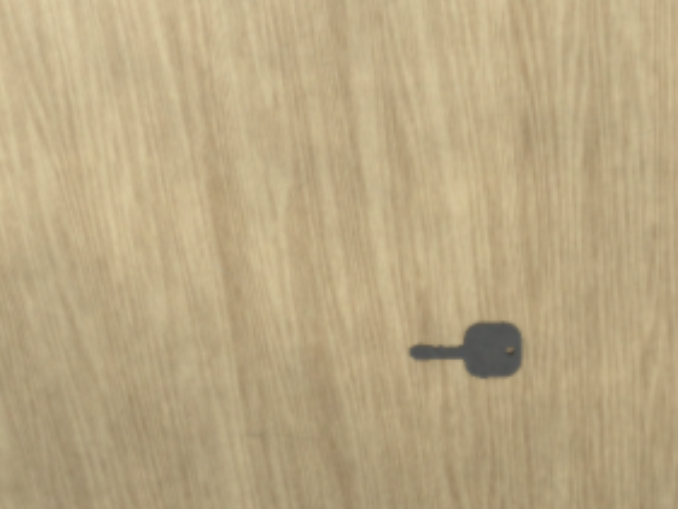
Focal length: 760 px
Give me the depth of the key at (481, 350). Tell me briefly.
The range from the camera to the key at (481, 350) is 32cm.

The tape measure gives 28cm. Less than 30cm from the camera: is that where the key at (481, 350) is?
Yes

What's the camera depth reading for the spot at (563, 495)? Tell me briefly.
Relative to the camera, the spot at (563, 495) sits at a depth of 30cm.

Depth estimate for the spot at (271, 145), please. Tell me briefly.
The spot at (271, 145) is at a depth of 27cm.

